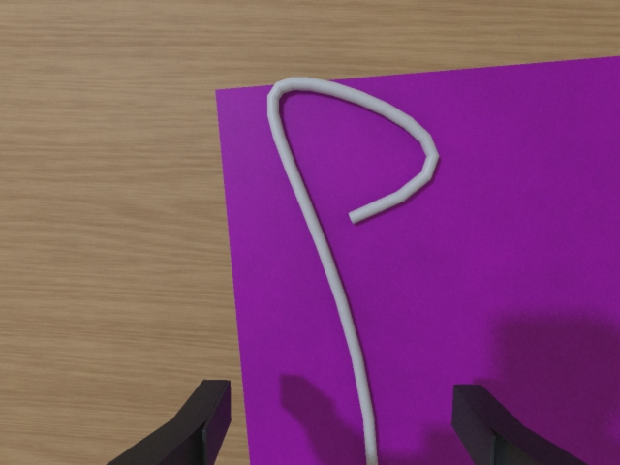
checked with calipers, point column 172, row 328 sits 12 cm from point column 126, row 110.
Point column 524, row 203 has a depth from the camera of 18 cm.
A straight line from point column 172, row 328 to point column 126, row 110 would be 12 cm long.
